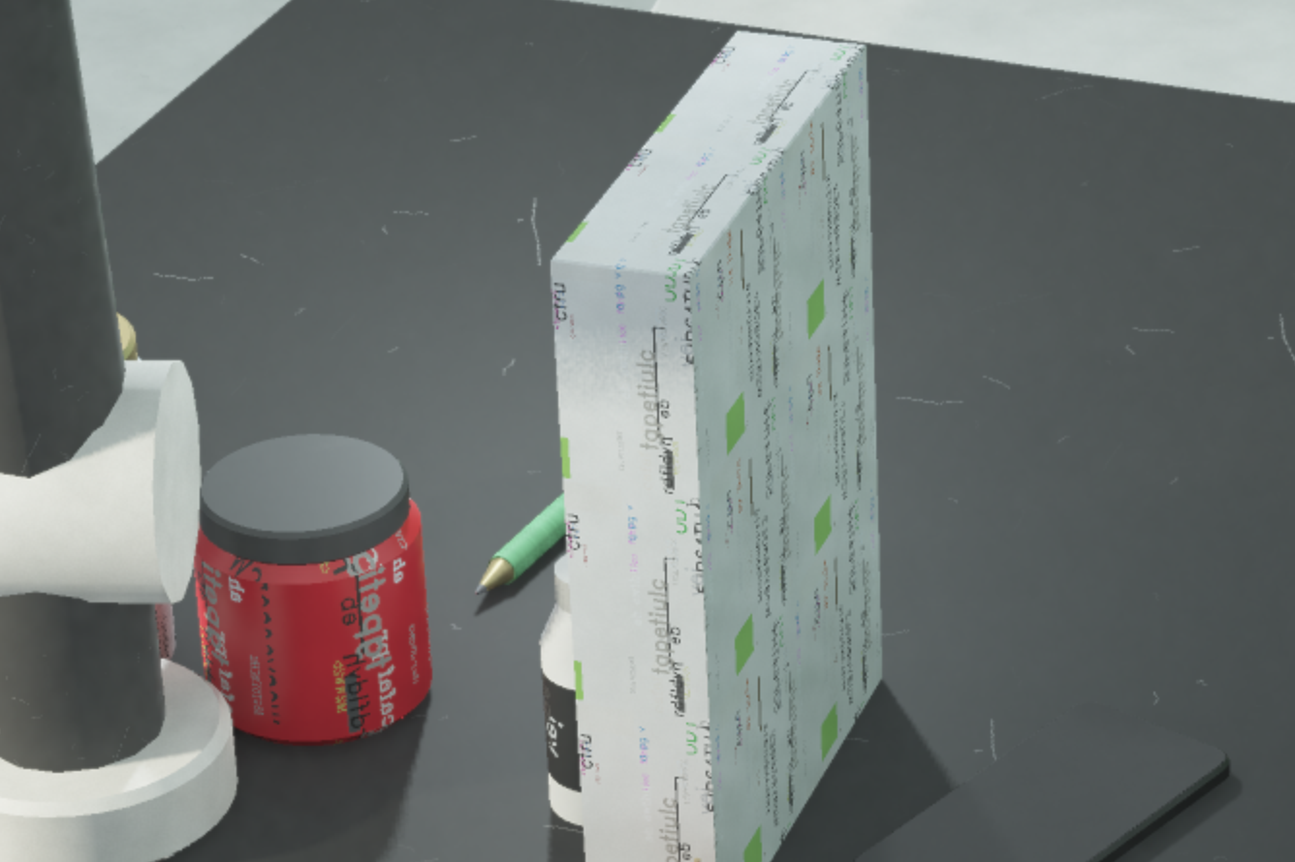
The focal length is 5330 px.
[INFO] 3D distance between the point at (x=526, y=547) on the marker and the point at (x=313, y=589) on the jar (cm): 17
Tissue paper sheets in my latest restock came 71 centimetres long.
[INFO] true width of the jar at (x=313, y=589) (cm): 9
